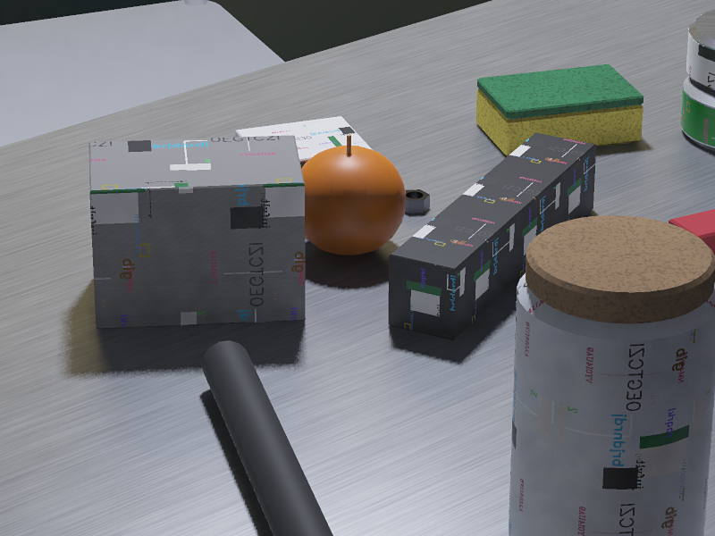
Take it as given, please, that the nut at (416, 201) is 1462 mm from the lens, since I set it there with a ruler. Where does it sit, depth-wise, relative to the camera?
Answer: 1462 mm
